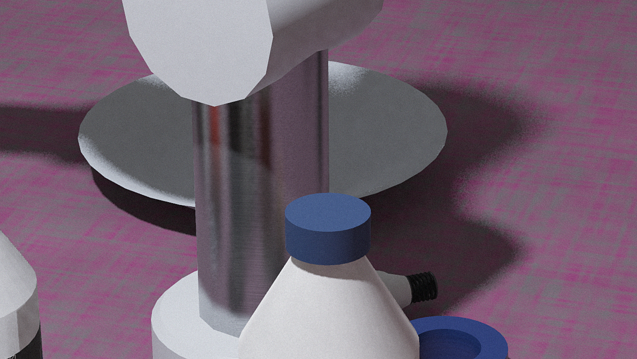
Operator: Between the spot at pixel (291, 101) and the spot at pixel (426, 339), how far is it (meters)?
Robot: around 0.147m
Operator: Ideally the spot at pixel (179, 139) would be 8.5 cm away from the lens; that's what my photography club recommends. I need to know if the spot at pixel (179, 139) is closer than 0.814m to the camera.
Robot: no
